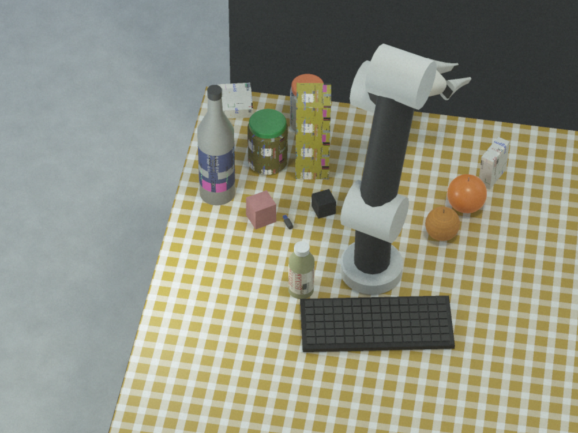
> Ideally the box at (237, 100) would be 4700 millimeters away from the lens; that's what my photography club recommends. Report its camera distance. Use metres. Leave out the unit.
4.27
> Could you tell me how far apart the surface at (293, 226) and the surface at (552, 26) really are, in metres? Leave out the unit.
0.87
